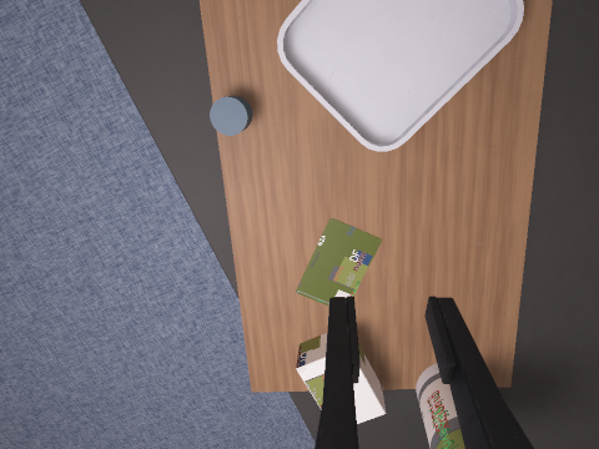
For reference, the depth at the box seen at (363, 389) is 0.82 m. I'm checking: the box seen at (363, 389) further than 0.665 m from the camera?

yes

